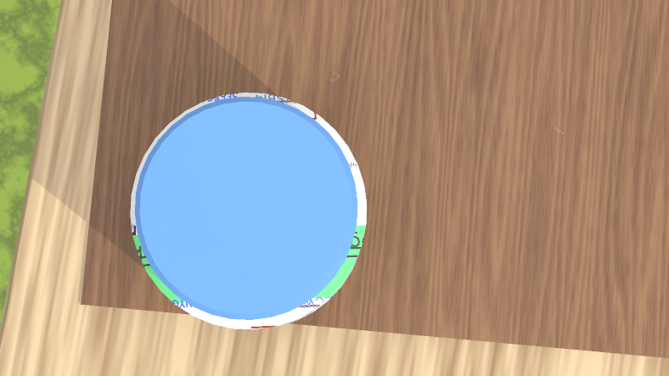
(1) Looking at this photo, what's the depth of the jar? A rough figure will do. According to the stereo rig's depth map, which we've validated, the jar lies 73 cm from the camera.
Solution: 73 cm.
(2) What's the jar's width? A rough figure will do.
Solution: 9 cm.
